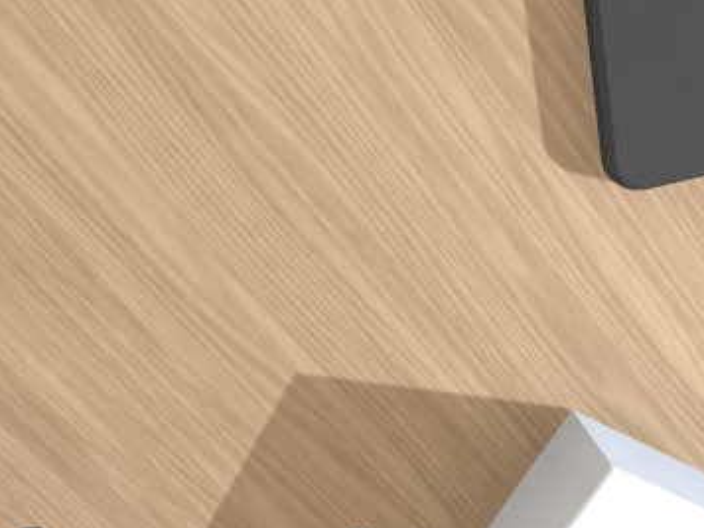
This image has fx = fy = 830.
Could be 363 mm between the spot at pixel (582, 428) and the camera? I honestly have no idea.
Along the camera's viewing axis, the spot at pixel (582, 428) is 271 mm out.
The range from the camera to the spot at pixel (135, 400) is 268 mm.
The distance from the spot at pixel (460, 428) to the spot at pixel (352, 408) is 37 mm.
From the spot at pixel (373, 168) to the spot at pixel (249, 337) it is 66 mm.
